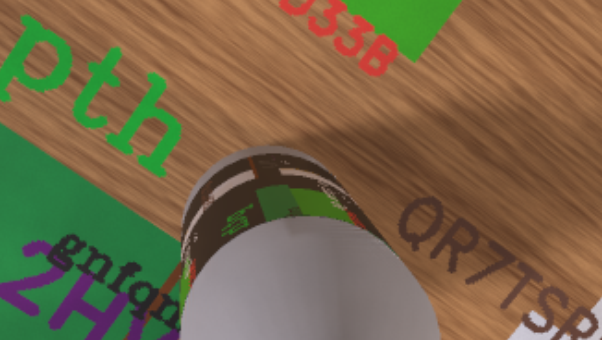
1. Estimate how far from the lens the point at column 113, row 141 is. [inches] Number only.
11.3
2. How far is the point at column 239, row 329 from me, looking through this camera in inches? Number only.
6.9
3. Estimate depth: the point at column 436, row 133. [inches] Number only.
11.8
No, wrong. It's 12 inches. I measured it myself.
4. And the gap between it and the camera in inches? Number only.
12
